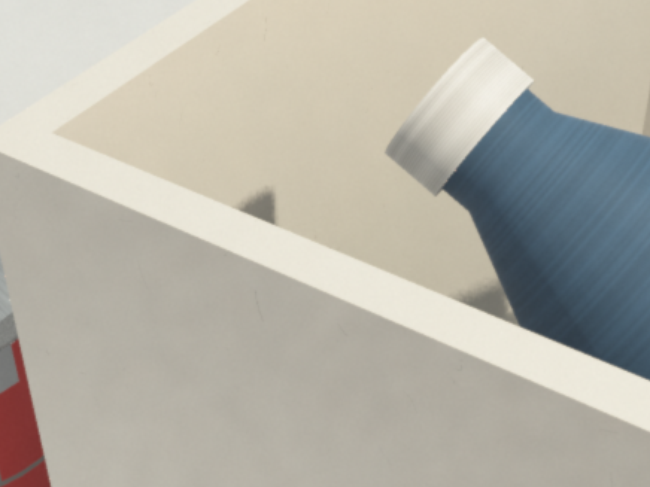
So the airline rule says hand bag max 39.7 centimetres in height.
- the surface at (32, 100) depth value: 64.4 centimetres.
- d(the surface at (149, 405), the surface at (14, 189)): 5 centimetres.
